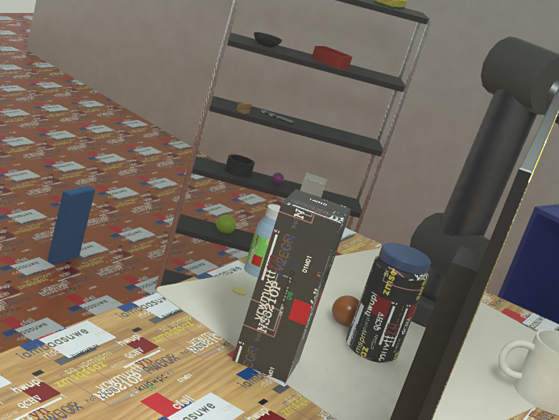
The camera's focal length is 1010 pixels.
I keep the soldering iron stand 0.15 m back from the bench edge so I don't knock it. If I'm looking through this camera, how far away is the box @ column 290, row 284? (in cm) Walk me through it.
True span ≈ 7.6 cm
Endpoints: (258, 274), (321, 296)
Apparent span = √((321 - 258)² + (296 - 274)²) = 67 px
Depth = focal length · true span / apparent span = 1010 · 7.6 / 67 = 114.6 cm
